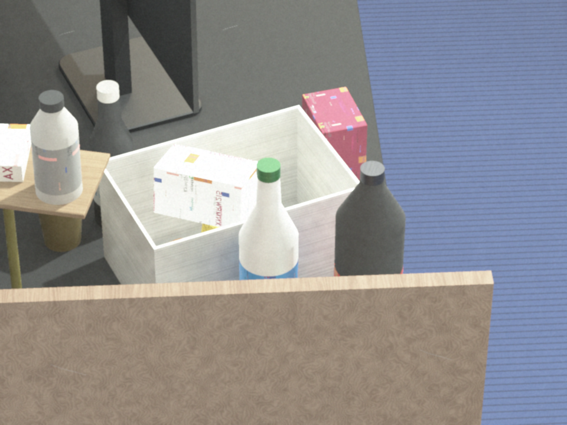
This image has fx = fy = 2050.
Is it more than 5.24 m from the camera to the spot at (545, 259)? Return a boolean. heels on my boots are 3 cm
False
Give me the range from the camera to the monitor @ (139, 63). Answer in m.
3.2
